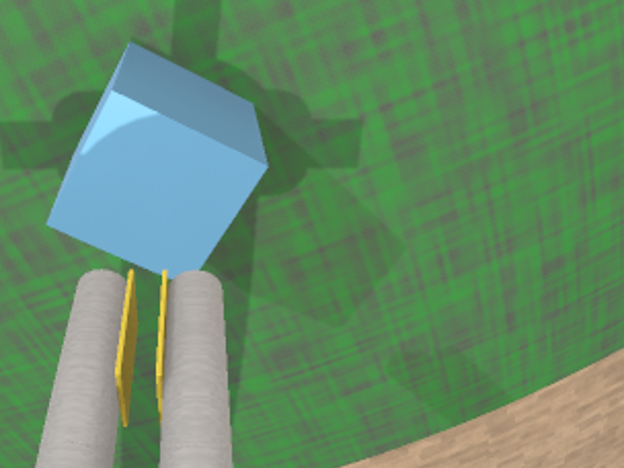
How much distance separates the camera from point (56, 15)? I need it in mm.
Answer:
about 189 mm
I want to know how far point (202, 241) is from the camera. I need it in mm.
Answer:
about 190 mm
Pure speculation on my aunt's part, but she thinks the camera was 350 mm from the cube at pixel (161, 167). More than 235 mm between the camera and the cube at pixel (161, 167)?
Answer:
no
